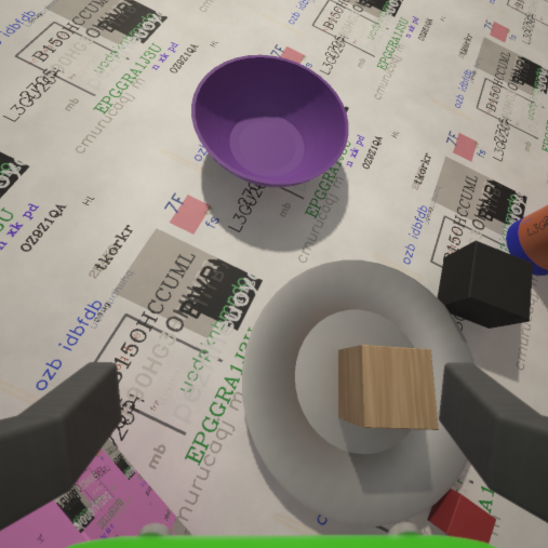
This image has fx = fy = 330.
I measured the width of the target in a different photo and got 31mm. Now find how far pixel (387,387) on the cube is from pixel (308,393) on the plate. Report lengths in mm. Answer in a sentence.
Measured in 3D, the distance from pixel (308,393) on the plate to pixel (387,387) on the cube is 64mm.
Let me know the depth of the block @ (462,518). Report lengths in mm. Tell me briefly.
The depth of the block @ (462,518) is 222mm.
